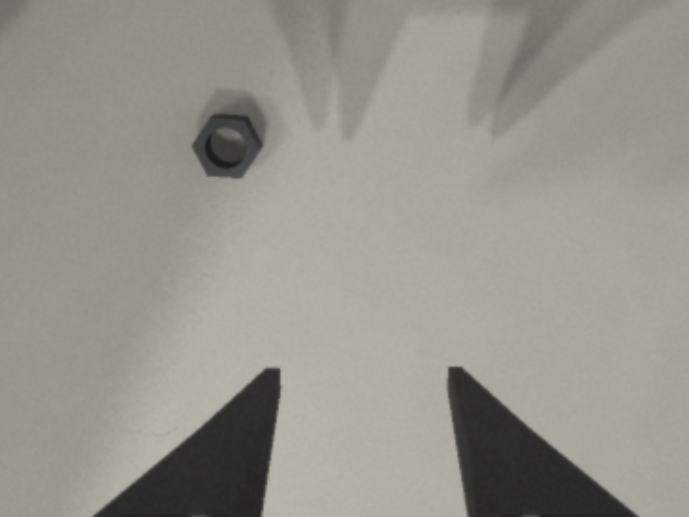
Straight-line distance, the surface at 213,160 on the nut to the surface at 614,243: 9.4 centimetres.
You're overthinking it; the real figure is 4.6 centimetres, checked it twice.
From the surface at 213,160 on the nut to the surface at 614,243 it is 4.6 centimetres.
